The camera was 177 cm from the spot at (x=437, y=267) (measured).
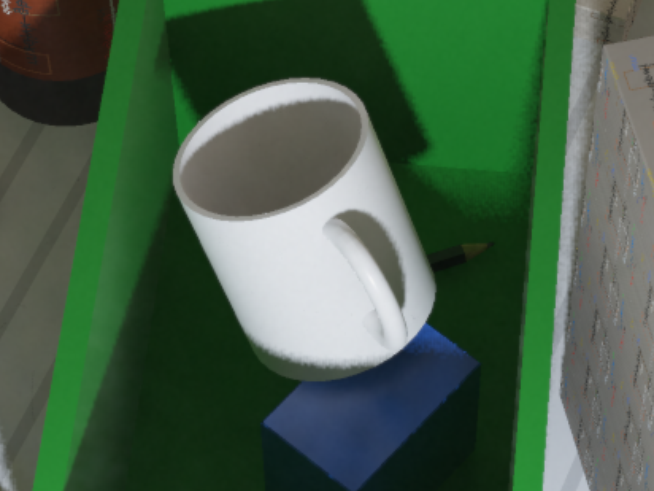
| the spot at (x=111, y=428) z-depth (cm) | 162 |
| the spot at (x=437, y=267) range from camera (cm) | 177 |
